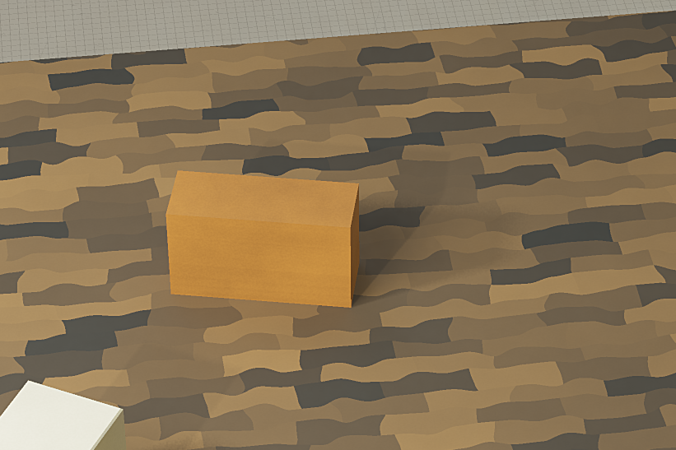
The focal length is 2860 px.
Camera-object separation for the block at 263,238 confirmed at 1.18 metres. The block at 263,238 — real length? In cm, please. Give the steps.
Depth = 118.0 cm (from the question)
Edge pixels: (167, 232), (358, 245)
Size in the image = √((358 - 167)² + (245 - 232)²) = 191 px
Physical size = depth × size in the image / focal length = 118.0 × 191 / 2860 = 7.9 cm
